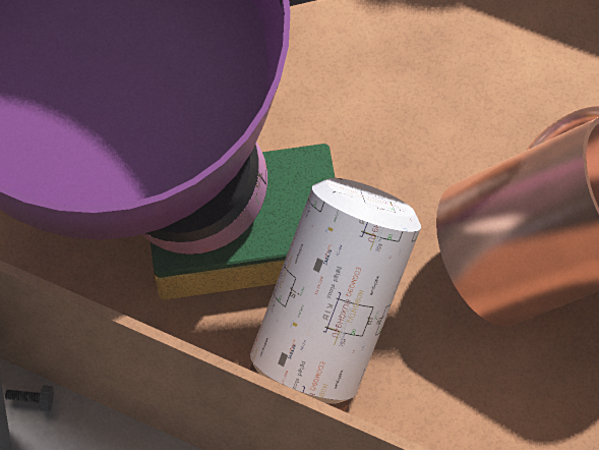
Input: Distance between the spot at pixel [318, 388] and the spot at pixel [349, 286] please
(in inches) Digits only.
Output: 2.3
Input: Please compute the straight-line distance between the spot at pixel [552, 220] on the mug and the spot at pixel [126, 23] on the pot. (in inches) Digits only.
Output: 10.4
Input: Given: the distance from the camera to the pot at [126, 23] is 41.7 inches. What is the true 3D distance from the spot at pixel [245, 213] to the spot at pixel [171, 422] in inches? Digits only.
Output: 4.6
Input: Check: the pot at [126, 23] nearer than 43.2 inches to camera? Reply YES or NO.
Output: YES
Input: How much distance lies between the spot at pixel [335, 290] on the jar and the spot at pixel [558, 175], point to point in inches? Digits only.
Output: 5
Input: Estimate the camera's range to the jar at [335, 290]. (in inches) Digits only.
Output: 39.4
